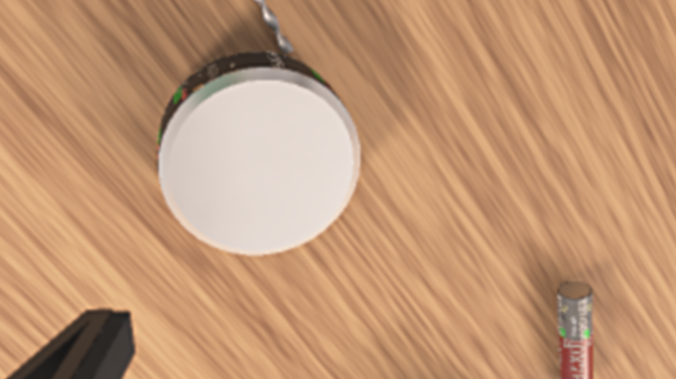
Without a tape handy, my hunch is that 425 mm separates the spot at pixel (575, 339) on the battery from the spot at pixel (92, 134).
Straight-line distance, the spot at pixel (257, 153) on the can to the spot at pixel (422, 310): 142 mm.
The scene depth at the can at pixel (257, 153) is 366 mm.
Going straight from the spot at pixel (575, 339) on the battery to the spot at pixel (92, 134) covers 265 mm.
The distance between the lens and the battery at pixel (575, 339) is 462 mm.
